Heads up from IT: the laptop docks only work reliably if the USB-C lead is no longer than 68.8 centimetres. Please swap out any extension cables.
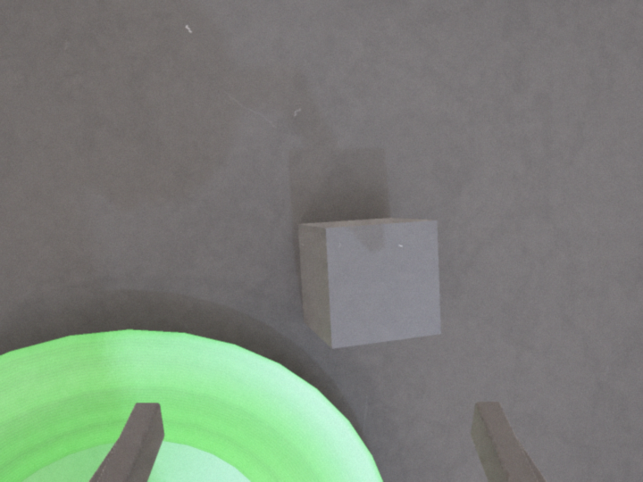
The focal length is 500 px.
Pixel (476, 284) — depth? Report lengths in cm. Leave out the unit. 26.3
